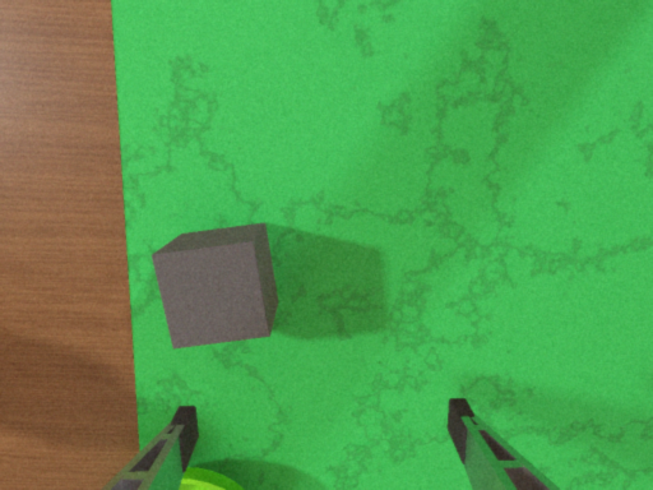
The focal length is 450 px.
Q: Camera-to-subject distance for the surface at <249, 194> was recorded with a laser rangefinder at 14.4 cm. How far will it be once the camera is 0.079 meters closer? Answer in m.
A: 0.065 meters.
